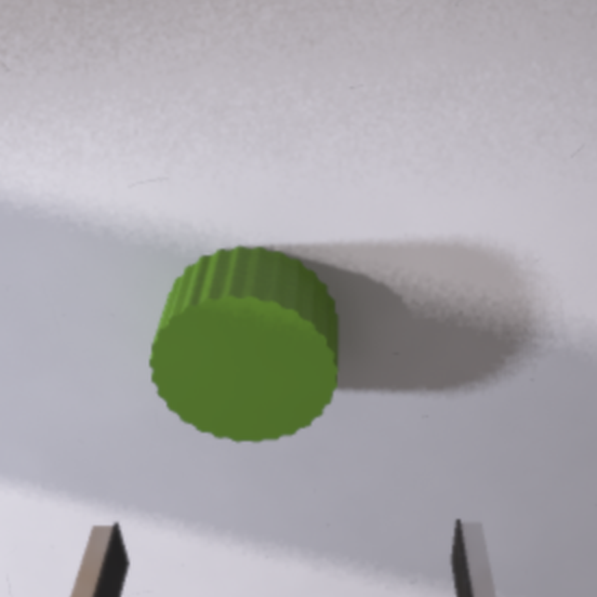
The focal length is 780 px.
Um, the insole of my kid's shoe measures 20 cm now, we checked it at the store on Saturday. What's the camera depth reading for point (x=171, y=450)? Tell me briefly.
The depth of point (x=171, y=450) is 24 cm.

